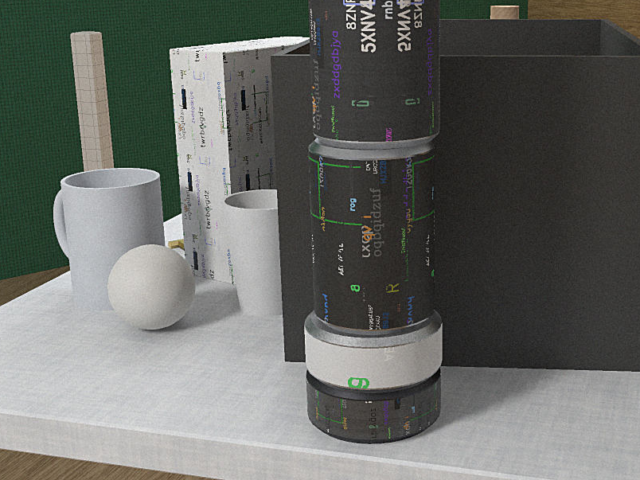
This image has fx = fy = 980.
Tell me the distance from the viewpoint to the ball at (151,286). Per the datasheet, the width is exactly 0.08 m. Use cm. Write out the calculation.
True size ≈ 8.0 cm (given)
Edges: (120, 317), (181, 256)
Size in the image = √((181 − 120)² + (317 − 256)²) = 86 px
Depth = focal length × true size ÷ size in the image = 980 × 8.0 ÷ 86 = 91.2 cm
